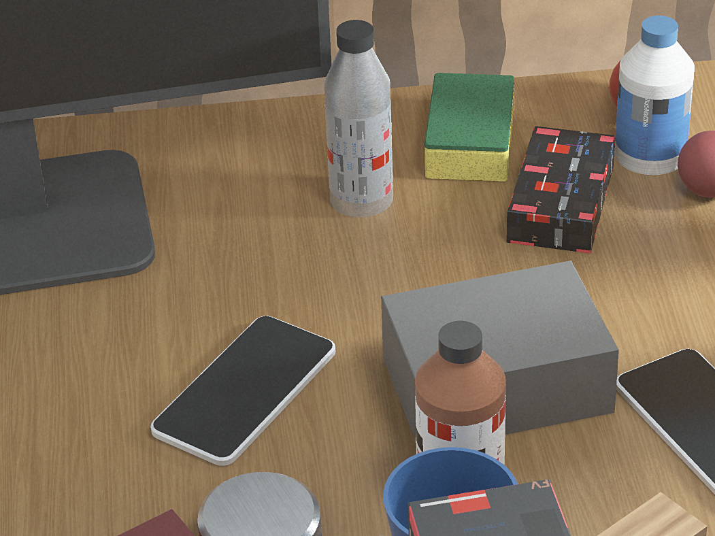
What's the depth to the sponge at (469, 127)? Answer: 1.73 meters
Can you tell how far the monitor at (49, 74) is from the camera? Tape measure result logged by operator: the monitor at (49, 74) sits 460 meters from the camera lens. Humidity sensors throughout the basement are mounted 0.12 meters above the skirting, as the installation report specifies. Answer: Roughly 1.61 meters. The 460 meters figure must have the wrong number or unit.
